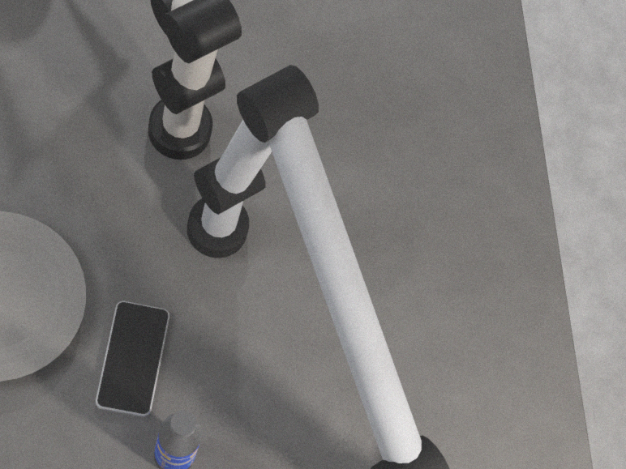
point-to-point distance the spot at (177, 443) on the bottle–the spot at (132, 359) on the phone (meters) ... 0.19
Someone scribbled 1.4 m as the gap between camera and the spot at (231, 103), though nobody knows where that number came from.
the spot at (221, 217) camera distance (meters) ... 2.14
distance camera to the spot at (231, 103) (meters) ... 2.32
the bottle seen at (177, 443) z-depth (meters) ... 2
